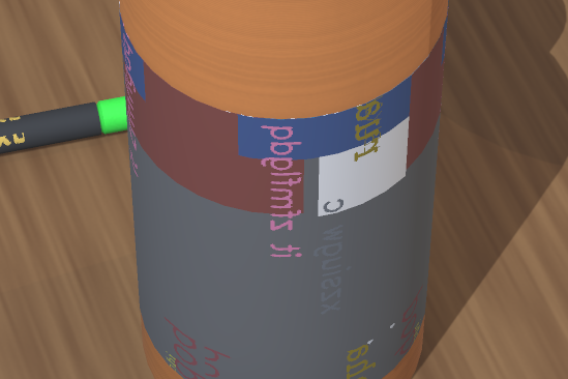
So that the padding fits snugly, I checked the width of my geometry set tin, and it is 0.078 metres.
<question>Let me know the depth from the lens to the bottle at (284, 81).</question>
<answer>Approx. 0.505 metres</answer>
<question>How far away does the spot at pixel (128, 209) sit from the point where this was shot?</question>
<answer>Approx. 0.648 metres</answer>
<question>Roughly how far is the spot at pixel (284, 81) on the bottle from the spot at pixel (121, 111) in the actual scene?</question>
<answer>Approx. 0.157 metres</answer>
